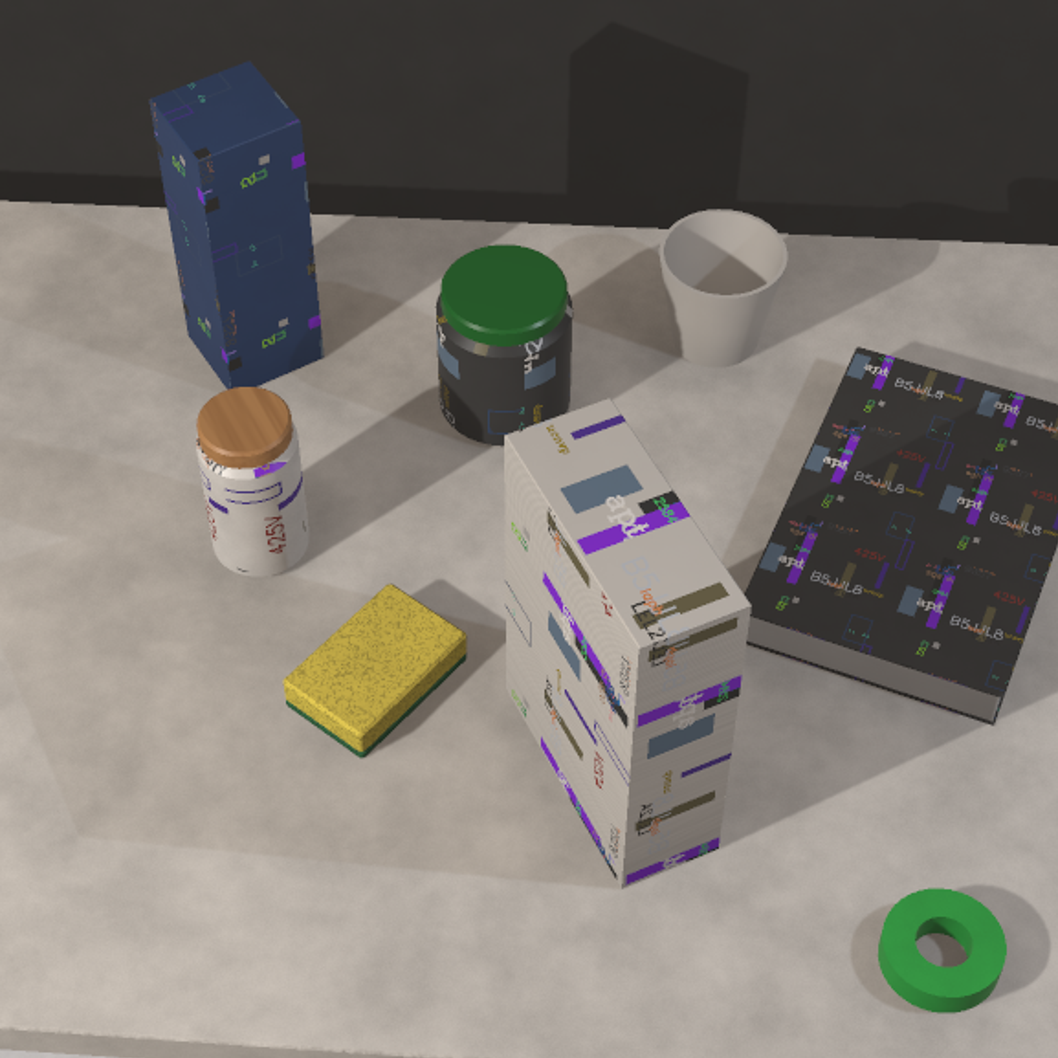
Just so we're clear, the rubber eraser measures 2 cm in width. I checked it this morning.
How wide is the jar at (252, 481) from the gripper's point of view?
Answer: 6 cm
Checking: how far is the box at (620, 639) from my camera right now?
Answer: 112.8 cm
